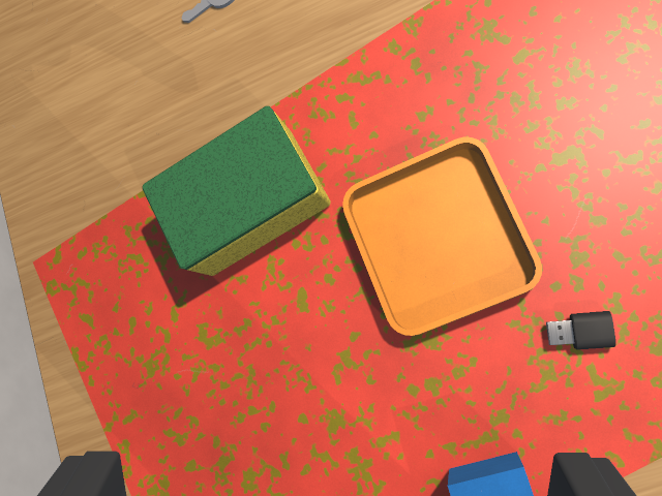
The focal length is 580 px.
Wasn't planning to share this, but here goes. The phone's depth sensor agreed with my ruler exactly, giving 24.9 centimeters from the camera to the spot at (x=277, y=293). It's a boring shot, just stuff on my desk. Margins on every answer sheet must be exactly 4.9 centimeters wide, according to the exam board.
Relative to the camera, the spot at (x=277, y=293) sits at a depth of 24.9 centimeters.
